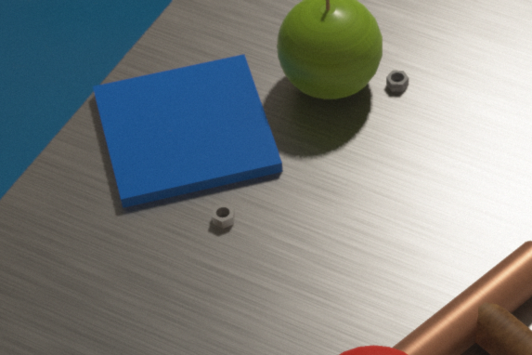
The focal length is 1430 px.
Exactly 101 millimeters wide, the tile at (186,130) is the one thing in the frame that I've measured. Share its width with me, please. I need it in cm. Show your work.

Physical size ≈ 10.1 cm (your figure)
There's nothing to calculate: the width is 10.1 cm.
